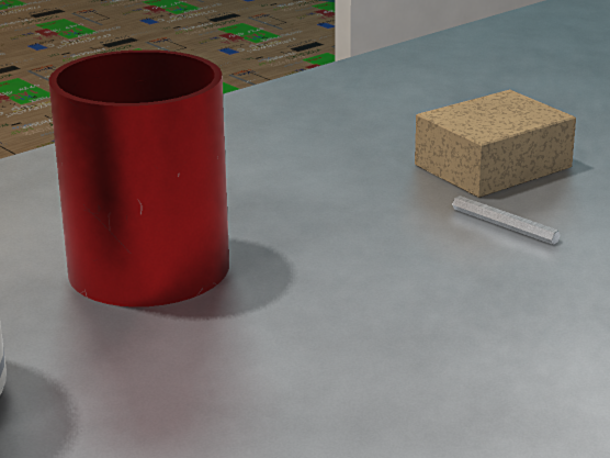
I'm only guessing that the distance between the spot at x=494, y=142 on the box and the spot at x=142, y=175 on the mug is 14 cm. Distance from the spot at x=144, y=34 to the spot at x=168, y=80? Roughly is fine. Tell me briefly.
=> I get 342 cm.
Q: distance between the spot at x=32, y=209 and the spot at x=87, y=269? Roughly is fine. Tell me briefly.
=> It comes to 10 cm.
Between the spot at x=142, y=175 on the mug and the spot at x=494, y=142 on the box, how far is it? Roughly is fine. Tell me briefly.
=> 19 cm or so.
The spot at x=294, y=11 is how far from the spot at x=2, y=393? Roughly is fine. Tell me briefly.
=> Somewhere around 374 cm.
